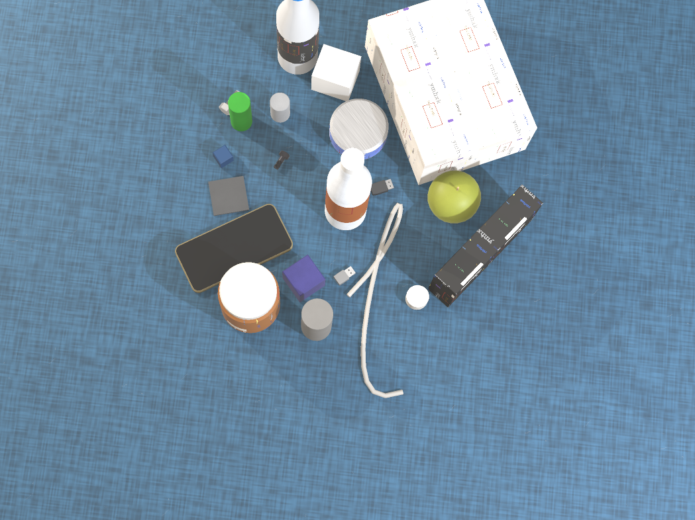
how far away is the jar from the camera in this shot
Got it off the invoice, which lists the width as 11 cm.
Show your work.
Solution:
True size = 11.0 cm, as given
Edges: (218, 297), (279, 297)
Size in pixels = 279 - 218 = 61 px
Focal length: about 1230 px
Depth = focal length * true size / size in pixels = 1230 * 11.0 / 61 = 221.8 cm
